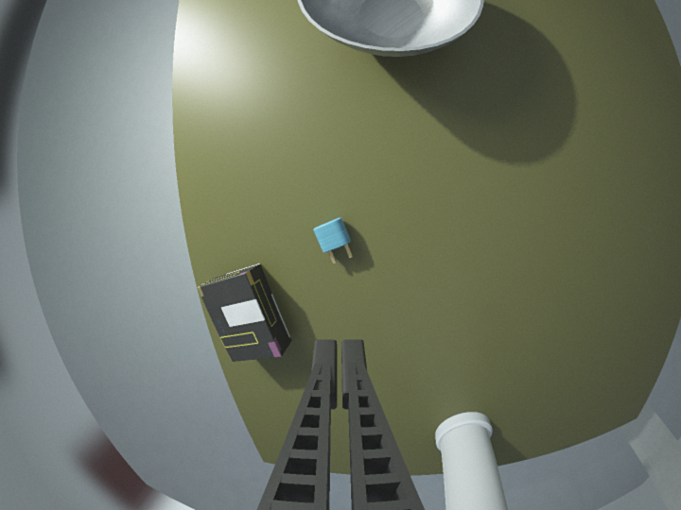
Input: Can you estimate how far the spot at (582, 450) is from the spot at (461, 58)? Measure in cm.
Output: About 280.4 centimetres, straight-line.
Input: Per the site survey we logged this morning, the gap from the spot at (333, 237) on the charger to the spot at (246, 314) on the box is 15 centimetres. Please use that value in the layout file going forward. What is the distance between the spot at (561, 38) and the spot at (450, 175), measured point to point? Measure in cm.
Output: It comes to 28.6 centimetres.
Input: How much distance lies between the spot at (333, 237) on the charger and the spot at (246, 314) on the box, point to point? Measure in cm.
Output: You said it's 15 centimetres.
